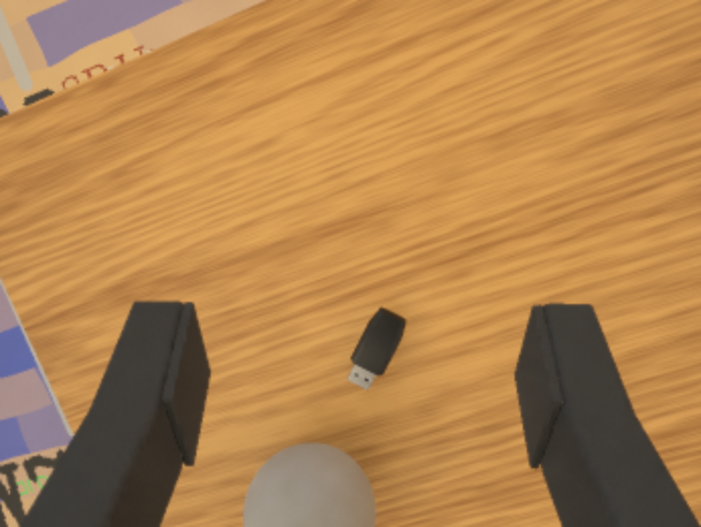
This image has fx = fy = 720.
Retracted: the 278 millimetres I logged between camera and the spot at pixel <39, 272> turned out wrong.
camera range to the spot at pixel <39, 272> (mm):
261
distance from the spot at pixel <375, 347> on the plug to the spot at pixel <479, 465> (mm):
55
